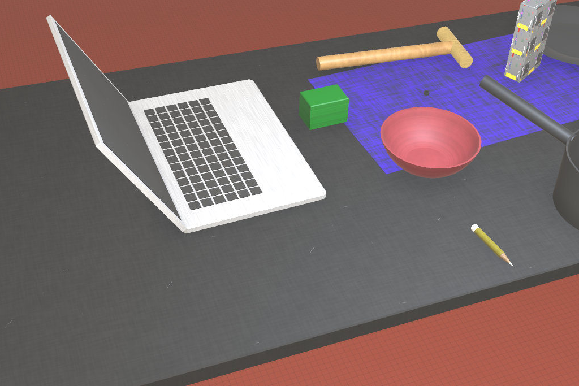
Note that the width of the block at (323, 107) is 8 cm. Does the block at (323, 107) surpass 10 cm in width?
no

